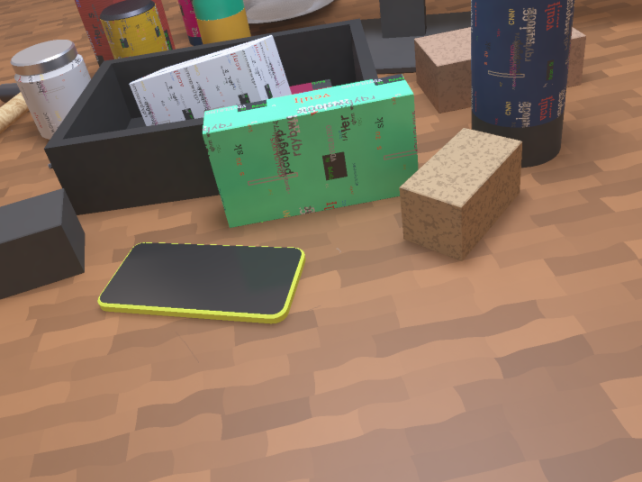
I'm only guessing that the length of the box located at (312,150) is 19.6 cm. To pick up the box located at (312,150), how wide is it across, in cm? 9.9
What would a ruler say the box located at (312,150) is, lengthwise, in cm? 16.3
